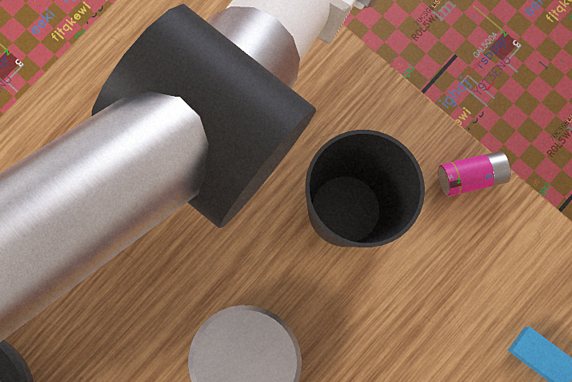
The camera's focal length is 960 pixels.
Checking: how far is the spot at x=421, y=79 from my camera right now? 56.8 inches
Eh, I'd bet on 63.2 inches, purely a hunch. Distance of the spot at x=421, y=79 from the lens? 56.8 inches
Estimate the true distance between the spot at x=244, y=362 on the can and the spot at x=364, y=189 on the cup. 6.7 inches
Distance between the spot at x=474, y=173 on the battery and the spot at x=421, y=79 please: 27.6 inches
